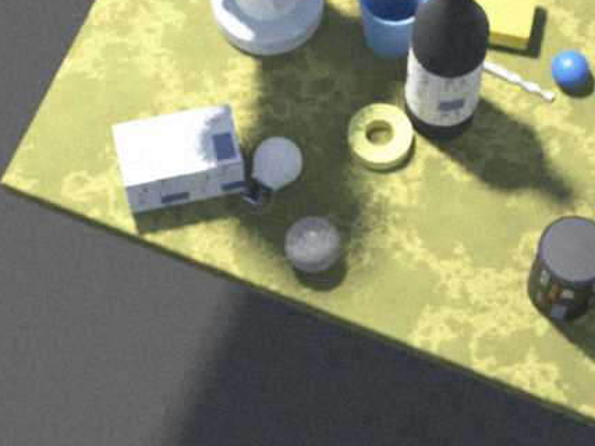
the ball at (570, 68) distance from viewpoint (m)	1.95
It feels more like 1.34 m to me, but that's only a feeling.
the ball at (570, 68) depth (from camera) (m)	1.95
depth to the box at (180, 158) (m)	1.88
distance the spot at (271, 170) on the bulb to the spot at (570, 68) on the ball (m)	0.34
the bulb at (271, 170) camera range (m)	1.91
